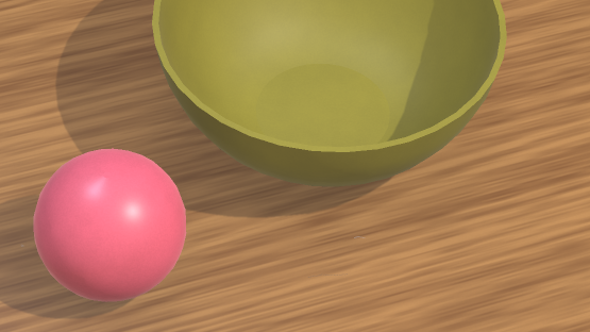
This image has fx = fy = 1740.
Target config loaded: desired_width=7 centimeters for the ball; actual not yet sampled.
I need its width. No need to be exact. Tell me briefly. Maybe 6 centimeters.
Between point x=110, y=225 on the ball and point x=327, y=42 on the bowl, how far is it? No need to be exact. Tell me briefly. Close to 20 centimeters.
